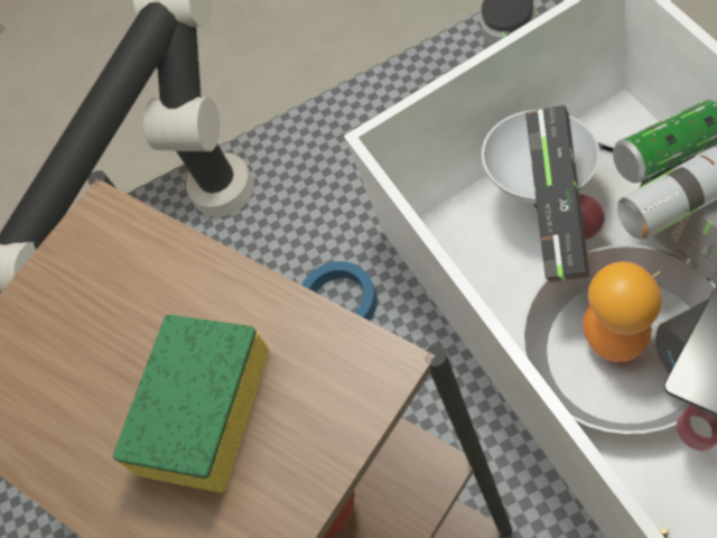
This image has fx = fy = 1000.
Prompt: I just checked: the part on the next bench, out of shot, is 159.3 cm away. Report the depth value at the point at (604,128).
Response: 134.9 cm.

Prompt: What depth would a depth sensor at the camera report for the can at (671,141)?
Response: 111.1 cm.

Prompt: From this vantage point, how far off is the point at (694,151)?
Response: 113 cm.

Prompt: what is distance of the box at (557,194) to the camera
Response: 113.4 cm.

